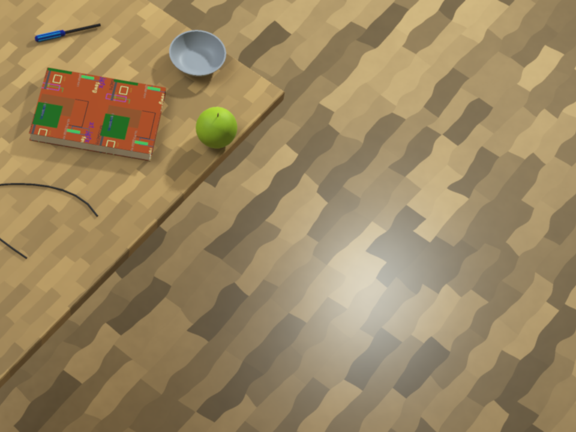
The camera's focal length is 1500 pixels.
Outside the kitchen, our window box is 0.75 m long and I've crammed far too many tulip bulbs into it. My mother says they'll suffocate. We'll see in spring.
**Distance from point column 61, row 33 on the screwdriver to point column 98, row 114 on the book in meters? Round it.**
approx 0.2 m

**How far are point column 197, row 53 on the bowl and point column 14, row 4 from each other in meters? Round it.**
Approximately 0.4 m.

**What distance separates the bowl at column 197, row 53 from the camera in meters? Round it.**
Maybe 3 m.

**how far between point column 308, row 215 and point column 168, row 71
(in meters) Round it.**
Straight line: 0.9 m.

